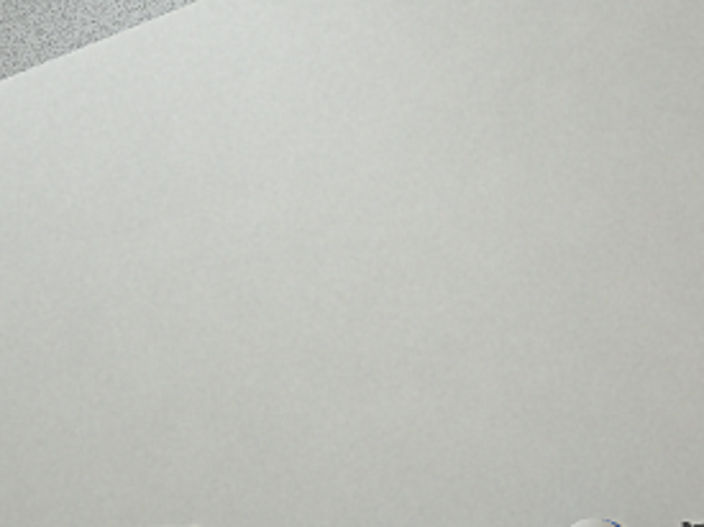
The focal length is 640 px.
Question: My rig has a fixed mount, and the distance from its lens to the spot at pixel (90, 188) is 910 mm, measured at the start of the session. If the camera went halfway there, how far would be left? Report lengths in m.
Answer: 0.455

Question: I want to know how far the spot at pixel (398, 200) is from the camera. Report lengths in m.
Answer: 0.694

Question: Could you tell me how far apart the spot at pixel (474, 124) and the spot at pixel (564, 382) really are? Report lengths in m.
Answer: 0.293

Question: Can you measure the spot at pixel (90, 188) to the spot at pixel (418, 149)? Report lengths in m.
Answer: 0.432

